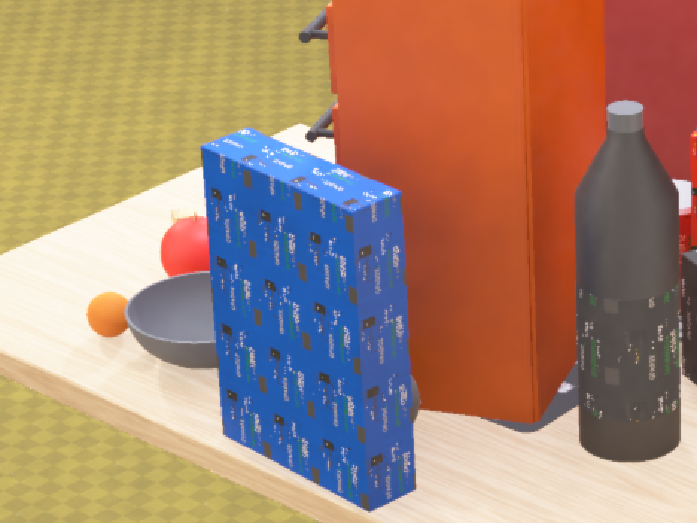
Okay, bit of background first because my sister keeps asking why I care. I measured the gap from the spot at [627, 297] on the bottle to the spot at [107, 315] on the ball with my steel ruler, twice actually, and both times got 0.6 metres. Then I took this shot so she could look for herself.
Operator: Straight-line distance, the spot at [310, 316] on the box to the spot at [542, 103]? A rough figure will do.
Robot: Roughly 0.3 metres
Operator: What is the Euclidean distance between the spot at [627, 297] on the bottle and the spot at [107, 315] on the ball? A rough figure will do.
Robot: 0.6 metres
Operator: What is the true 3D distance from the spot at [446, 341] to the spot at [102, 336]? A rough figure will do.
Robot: Roughly 0.4 metres
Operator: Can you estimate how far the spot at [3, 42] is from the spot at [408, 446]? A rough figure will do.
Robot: Roughly 3.2 metres
